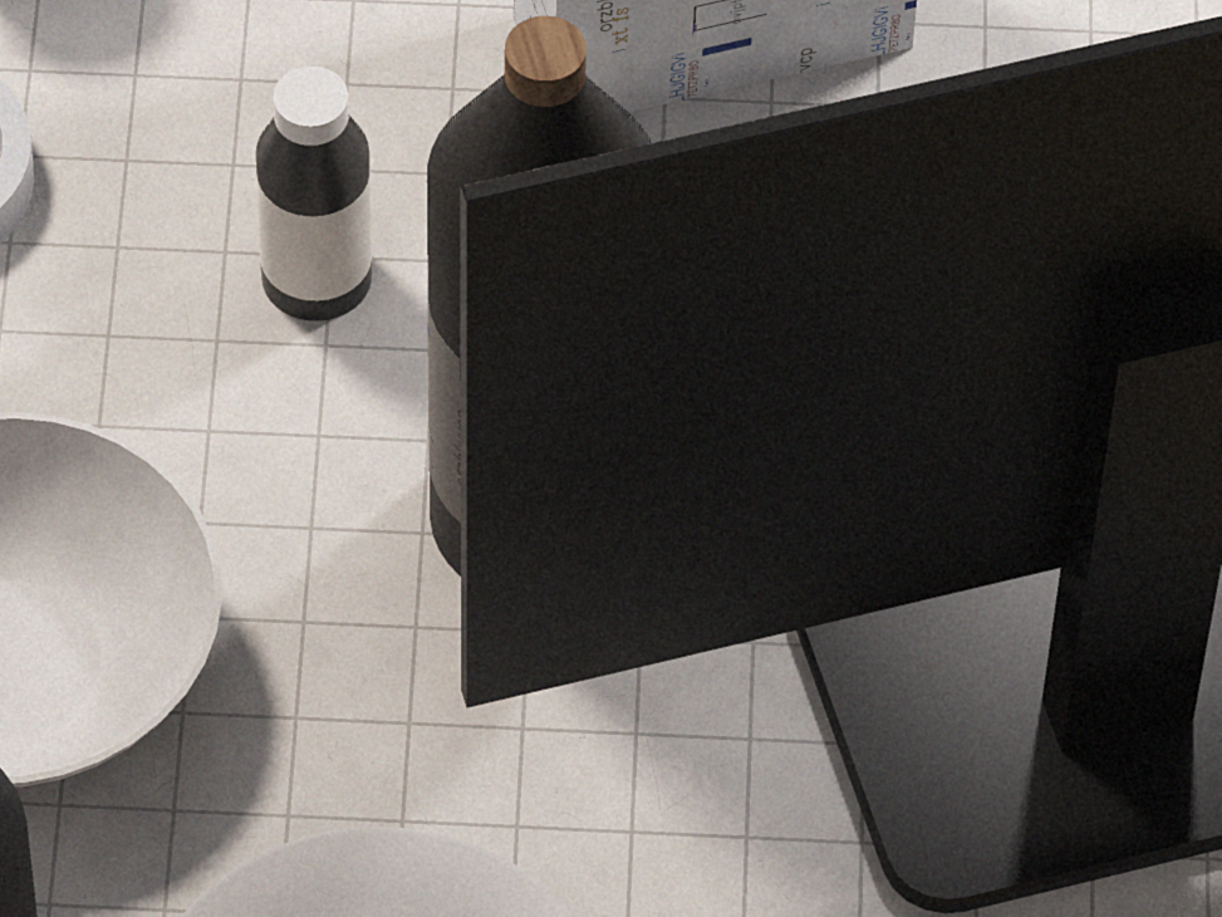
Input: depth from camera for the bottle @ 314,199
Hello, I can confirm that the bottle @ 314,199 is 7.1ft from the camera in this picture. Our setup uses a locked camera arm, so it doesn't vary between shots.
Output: 7.1ft
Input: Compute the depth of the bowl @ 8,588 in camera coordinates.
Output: about 7.1ft
